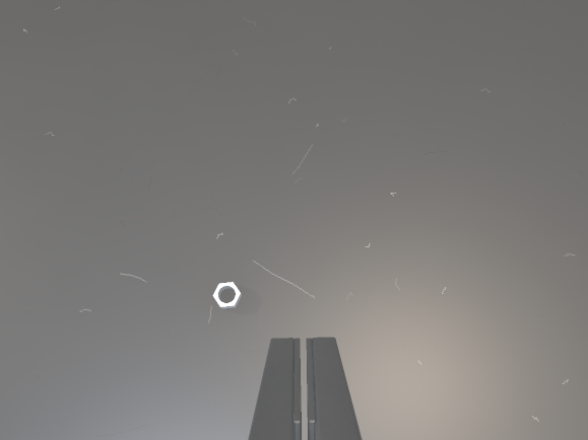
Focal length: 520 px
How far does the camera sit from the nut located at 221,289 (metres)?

0.214

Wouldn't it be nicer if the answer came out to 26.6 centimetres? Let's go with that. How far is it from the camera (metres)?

0.214

